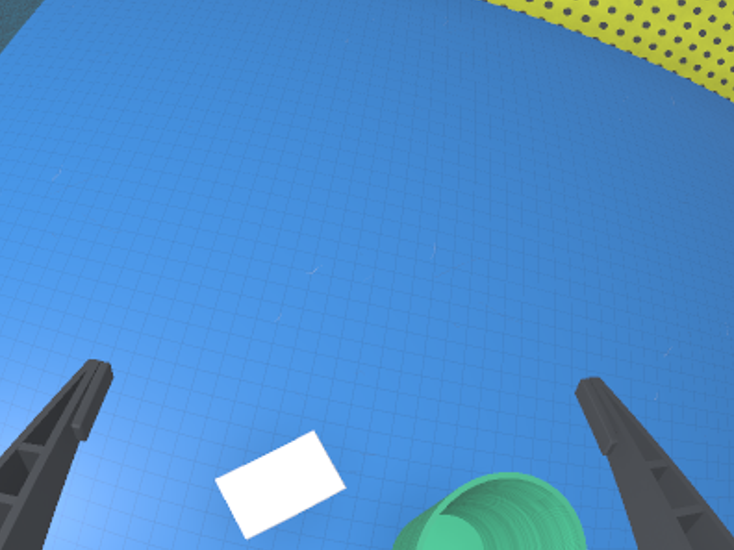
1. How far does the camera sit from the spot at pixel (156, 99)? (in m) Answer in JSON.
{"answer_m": 0.417}
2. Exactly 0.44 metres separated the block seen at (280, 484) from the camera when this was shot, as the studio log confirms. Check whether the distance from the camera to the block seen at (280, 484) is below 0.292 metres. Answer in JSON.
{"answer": false}
